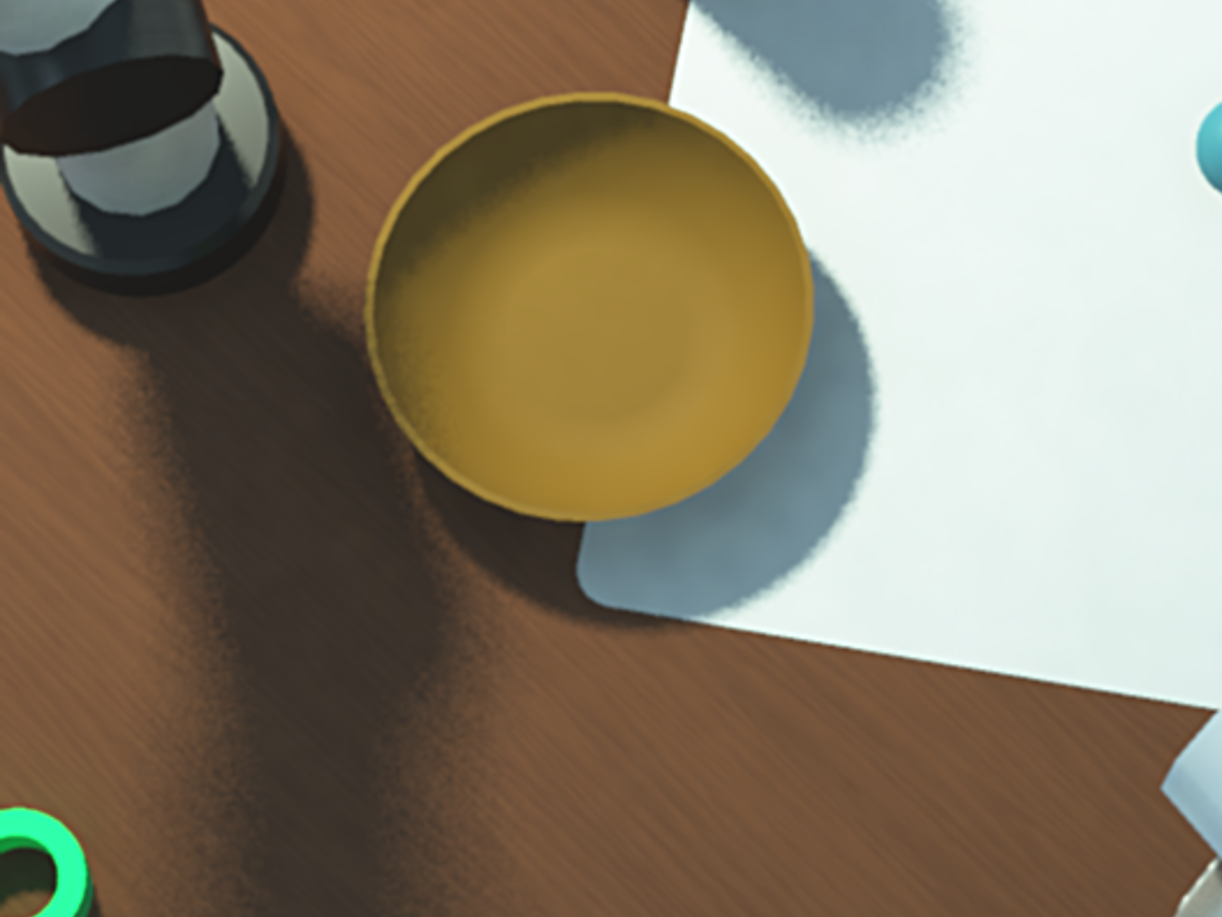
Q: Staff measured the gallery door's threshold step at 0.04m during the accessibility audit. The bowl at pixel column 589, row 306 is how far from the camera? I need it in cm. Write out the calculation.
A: Actual size ≈ 16.1 cm
Endpoints: (366, 306), (813, 306)
Apparent size = 813 - 366 = 447 px
Focal length ≈ 6150 px
Distance = focal length * actual size / apparent size = 6150 * 16.1 / 447 = 221.5 cm
